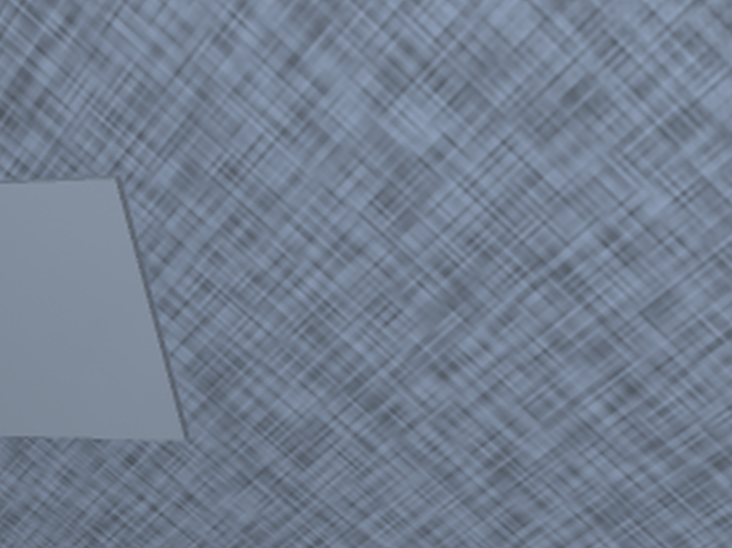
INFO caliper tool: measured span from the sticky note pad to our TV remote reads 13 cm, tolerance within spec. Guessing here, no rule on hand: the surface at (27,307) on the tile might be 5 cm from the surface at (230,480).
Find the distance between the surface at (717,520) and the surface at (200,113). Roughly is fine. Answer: ~15 cm
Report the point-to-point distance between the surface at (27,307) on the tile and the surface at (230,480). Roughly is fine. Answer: ~7 cm
